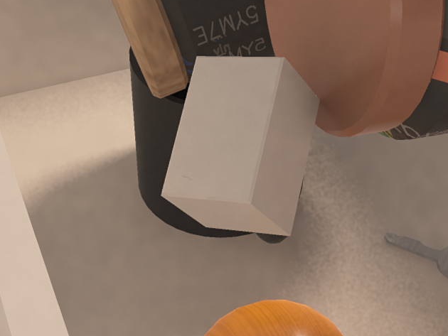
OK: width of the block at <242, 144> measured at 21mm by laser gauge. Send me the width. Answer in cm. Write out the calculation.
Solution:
Actual size ≈ 2.1 cm (your figure)
So the width is 2.1 cm.
